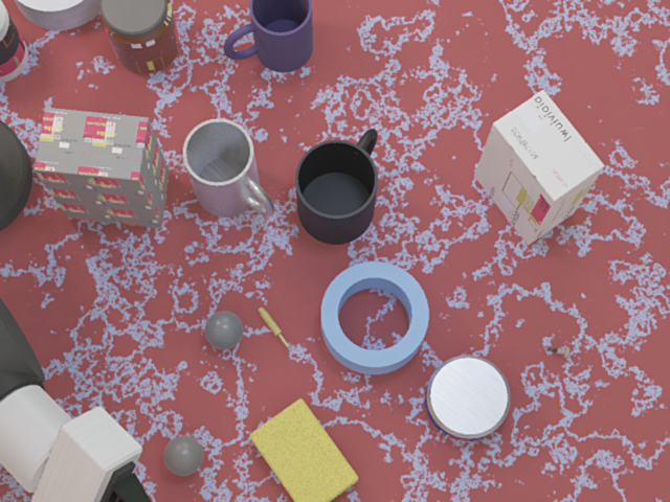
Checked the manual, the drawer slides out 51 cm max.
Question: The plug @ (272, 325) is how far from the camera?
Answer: 130 cm

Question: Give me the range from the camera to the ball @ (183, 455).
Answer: 123 cm

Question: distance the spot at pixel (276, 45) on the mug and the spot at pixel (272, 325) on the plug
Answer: 30 cm

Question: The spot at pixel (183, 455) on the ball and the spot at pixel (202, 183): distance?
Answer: 27 cm

